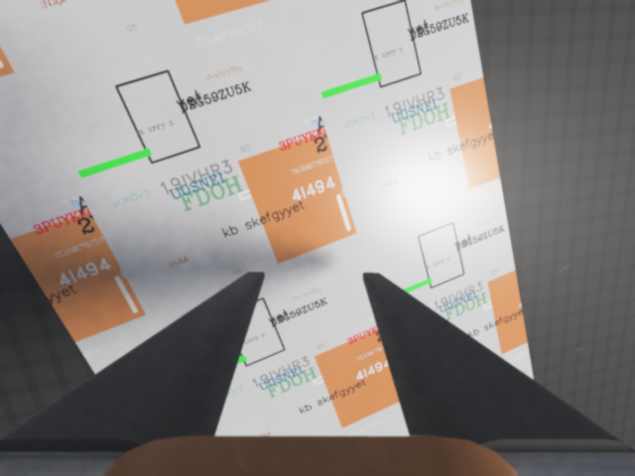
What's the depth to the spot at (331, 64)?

134 mm.

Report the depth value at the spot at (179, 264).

139 mm.

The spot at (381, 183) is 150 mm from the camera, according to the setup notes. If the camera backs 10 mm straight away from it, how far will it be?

160 mm.

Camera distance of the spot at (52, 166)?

122 mm.

